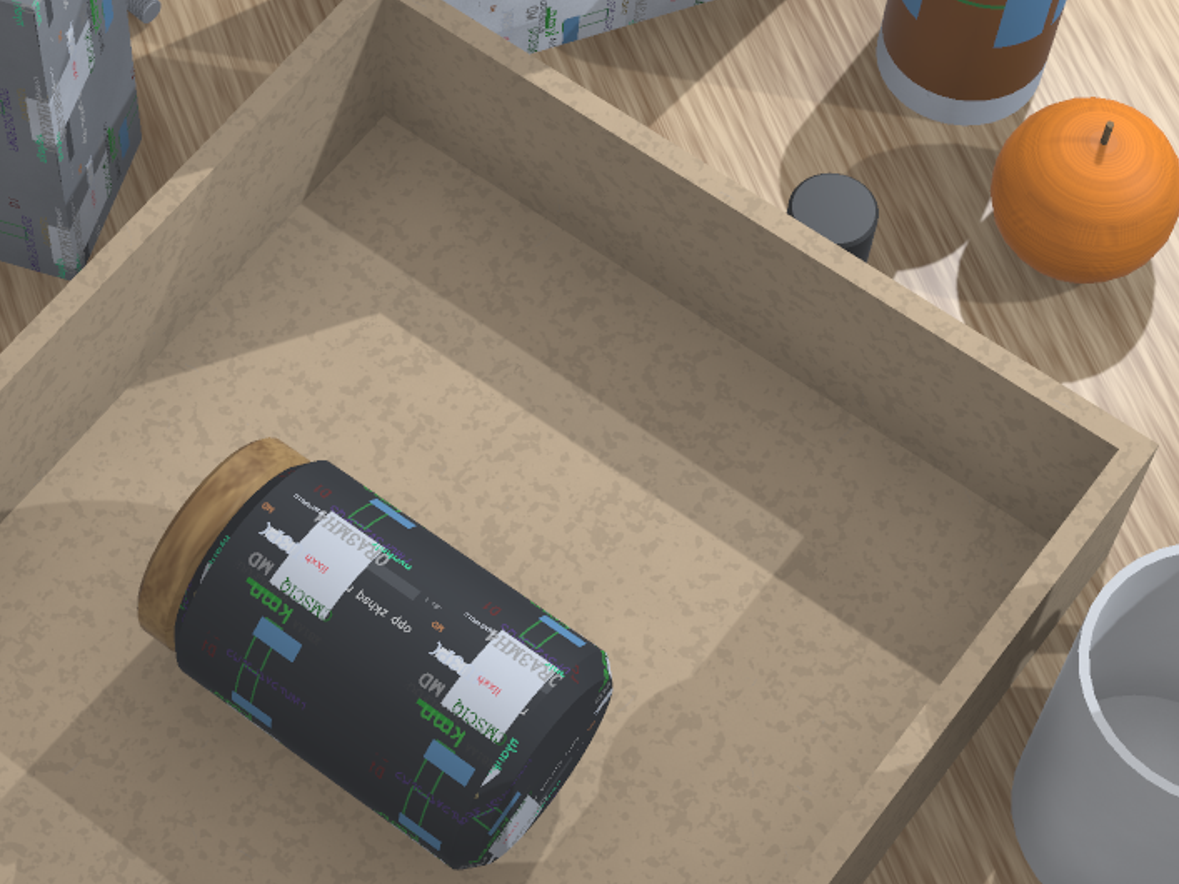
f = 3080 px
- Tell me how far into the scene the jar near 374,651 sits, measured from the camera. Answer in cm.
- Relative to the camera, the jar near 374,651 sits at a depth of 90.2 cm.
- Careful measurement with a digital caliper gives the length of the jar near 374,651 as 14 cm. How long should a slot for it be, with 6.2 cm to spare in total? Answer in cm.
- It works out to 20.2 cm.
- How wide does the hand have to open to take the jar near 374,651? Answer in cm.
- For the jar near 374,651, the width is 7.5 cm.
